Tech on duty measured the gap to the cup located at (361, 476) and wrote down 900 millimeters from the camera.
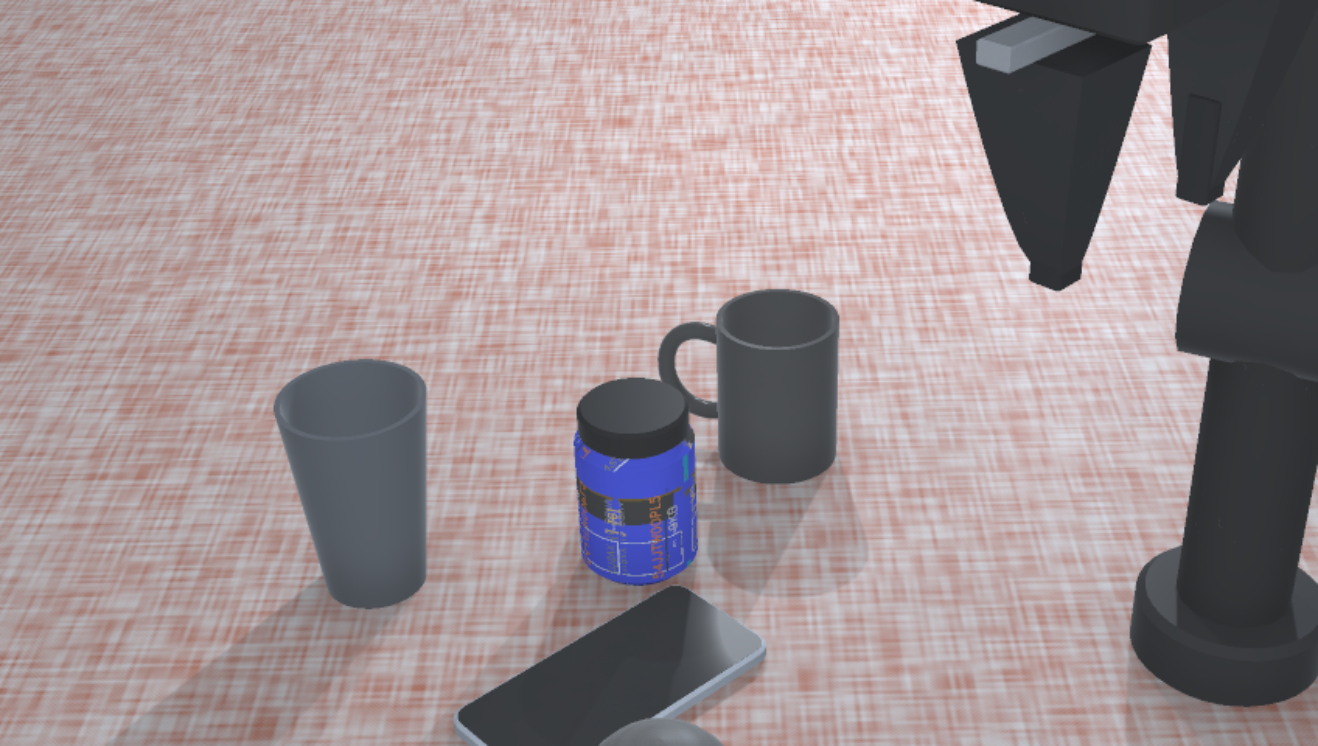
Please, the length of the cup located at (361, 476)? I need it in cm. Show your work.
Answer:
Depth = 90.0 cm (as stated)
Endpoints: (350, 361), (350, 605)
Size in pixels = 605 − 361 = 244 px
Focal length ≈ 1770 px
Real size = depth × size in pixels ÷ focal length = 90.0 × 244 ÷ 1770 = 12.4 cm
